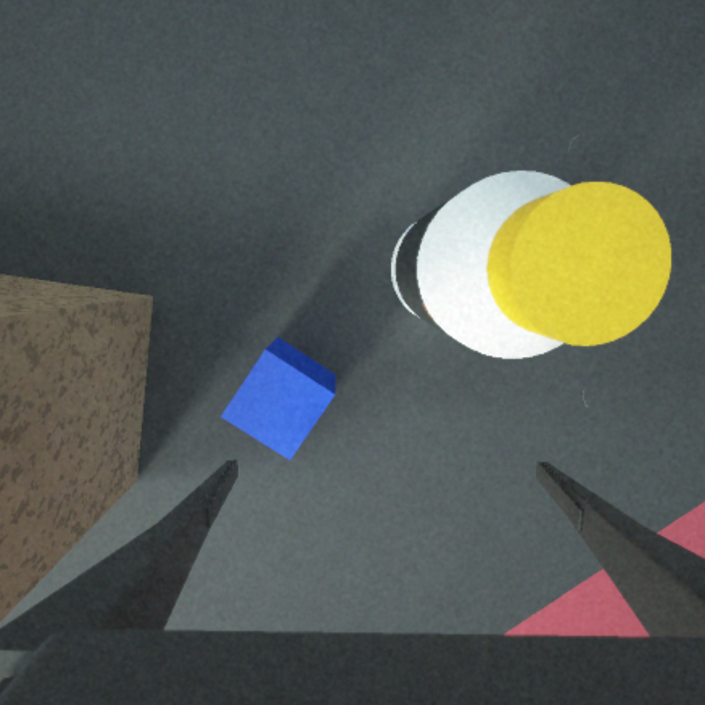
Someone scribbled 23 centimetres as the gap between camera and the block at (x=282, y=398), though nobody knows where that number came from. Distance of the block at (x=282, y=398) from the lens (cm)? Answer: That's 16.3 cm.
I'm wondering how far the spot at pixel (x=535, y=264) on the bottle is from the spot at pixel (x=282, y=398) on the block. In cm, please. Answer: Around 10.8 cm.
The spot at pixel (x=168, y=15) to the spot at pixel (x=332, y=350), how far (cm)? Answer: Approximately 15.1 cm.
